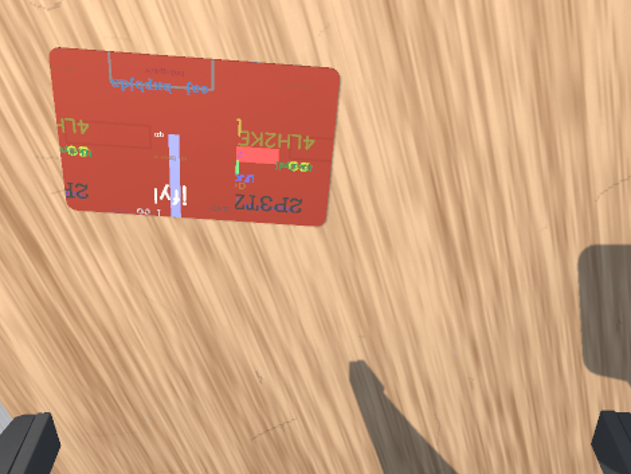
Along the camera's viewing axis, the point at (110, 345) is 10 inches out.
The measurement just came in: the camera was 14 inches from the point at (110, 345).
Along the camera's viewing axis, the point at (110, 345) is 14 inches out.
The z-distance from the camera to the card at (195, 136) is 12 inches.
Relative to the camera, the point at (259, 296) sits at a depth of 13 inches.
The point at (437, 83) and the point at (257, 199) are 4 inches apart.
